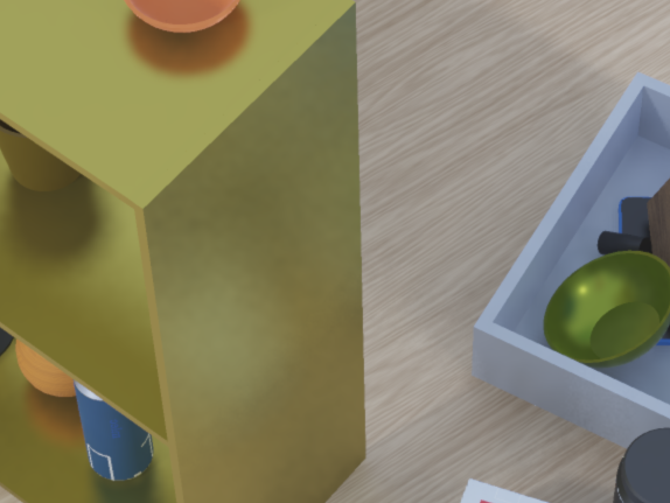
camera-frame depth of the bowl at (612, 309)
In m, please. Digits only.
2.21
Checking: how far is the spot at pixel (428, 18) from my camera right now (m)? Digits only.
2.41
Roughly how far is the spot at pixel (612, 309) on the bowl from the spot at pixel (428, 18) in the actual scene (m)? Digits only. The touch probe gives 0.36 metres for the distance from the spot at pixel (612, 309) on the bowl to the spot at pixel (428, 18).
0.36
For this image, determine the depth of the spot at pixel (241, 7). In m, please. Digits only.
1.67
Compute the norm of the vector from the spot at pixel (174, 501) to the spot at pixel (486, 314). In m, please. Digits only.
0.29
